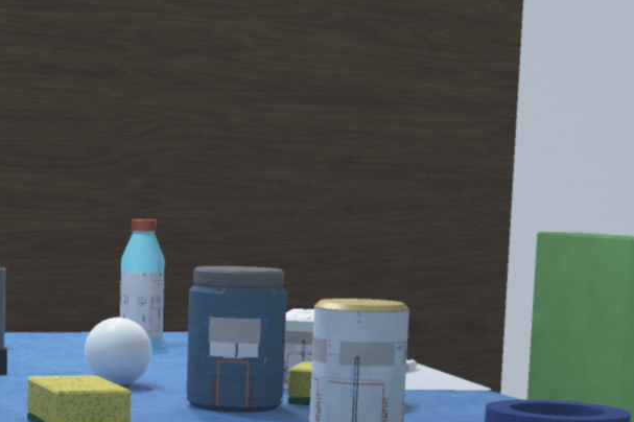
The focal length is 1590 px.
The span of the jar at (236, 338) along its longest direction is 0.13 meters.
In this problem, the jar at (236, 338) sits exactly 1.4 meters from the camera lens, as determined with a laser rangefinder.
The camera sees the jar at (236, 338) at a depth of 1.4 meters.
